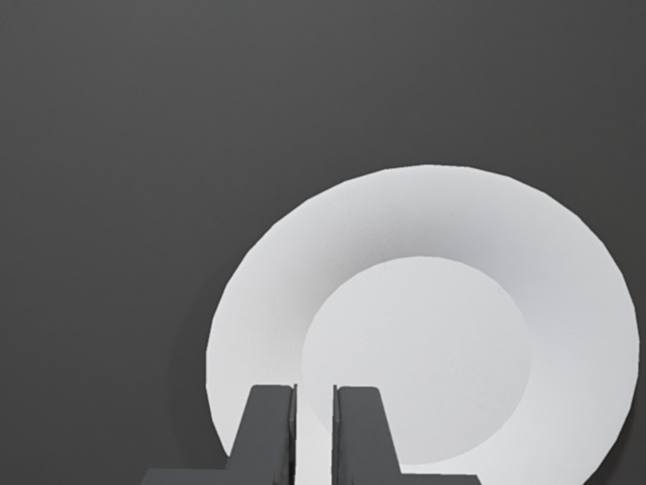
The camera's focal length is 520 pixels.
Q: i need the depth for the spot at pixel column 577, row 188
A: 198mm
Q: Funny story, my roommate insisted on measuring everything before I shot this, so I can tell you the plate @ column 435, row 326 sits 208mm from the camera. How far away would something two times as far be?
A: 416mm
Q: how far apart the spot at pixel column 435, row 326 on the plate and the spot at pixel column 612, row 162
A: 91mm
